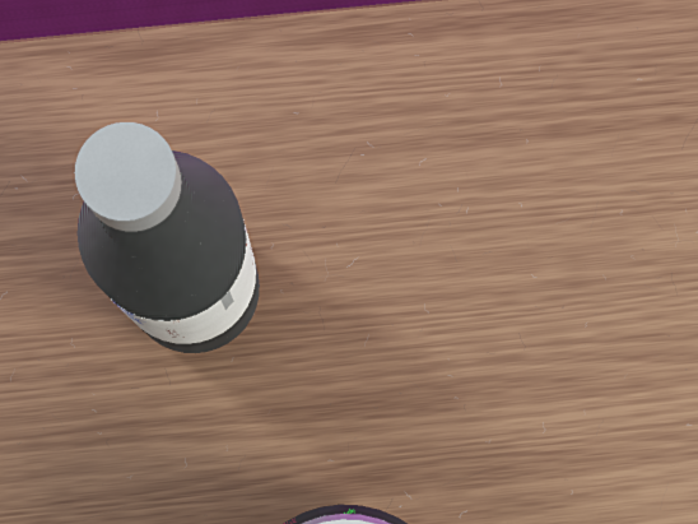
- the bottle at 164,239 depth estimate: 18.1 inches
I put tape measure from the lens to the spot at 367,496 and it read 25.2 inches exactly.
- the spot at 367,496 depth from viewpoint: 25.2 inches
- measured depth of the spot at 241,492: 25.2 inches
